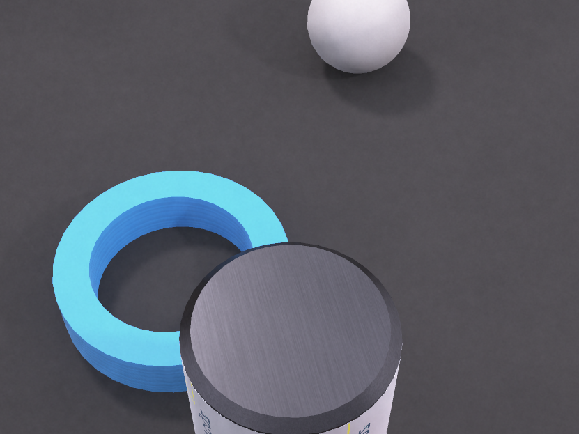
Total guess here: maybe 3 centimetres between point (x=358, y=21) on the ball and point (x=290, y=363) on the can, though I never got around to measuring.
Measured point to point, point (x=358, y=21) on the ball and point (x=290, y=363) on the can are 25 centimetres apart.
